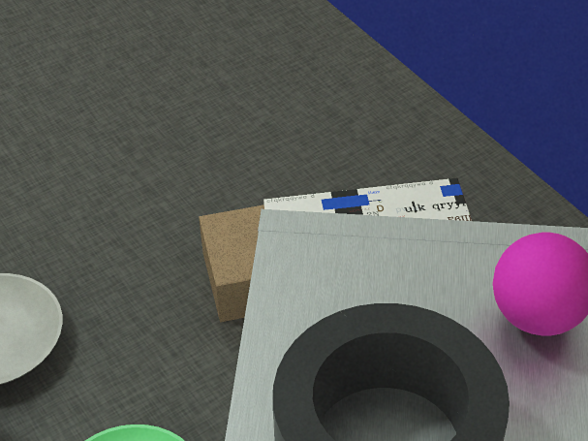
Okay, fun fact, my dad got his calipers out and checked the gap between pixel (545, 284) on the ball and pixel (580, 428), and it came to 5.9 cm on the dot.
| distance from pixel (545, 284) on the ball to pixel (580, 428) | 5.9 cm |
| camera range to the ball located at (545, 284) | 45.6 cm |
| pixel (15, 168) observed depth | 90.7 cm |
